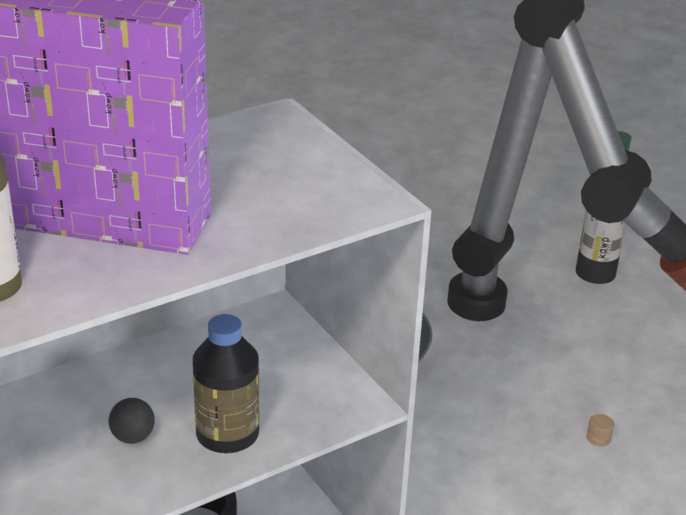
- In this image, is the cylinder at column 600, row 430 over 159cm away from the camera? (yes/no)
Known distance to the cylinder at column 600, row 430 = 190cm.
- Yes
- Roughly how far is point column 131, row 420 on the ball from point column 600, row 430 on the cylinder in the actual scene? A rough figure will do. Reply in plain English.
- I get 80cm.
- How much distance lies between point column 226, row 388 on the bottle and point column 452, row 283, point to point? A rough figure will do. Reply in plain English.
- I get 87cm.
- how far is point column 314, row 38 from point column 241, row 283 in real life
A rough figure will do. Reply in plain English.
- It comes to 157cm.
